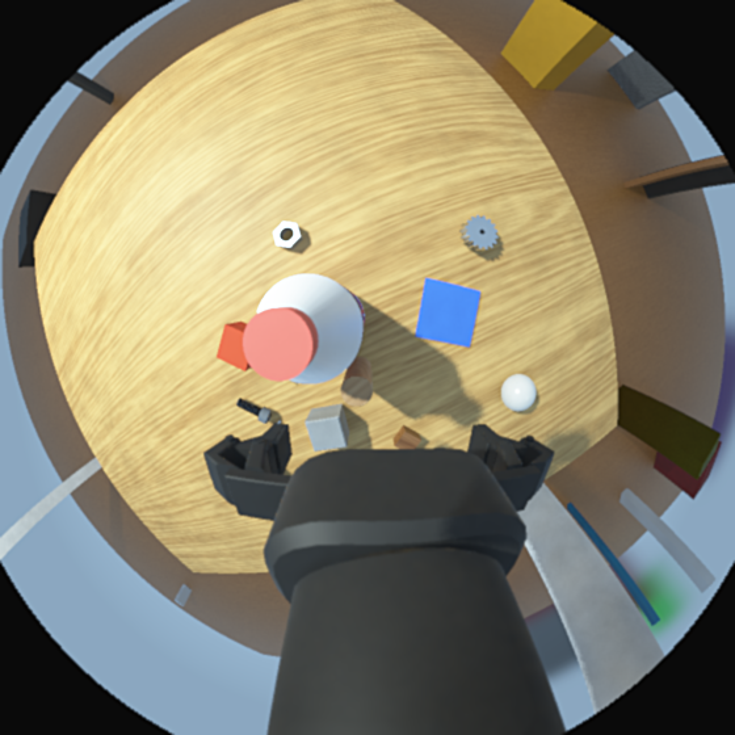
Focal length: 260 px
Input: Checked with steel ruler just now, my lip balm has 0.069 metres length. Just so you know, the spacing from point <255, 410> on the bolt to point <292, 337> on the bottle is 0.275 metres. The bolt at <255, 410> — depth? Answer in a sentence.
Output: The camera is 0.354 metres from the bolt at <255, 410>.
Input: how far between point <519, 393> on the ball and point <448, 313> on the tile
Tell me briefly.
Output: 0.149 metres
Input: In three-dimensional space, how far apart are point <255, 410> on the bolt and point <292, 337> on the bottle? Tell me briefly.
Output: 0.275 metres, going by the figure you gave.
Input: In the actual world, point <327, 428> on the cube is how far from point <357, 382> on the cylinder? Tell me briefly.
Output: 0.103 metres
